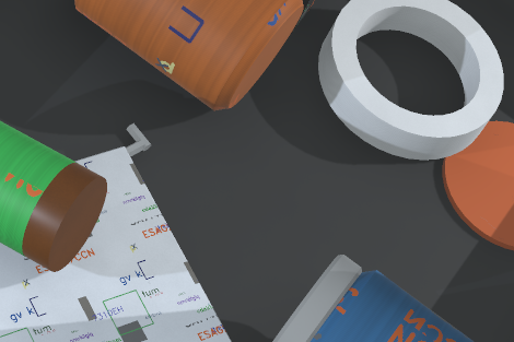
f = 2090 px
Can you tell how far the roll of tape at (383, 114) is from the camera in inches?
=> approximately 46 inches
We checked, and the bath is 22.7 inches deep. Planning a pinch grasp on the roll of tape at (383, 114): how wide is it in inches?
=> approximately 4.1 inches
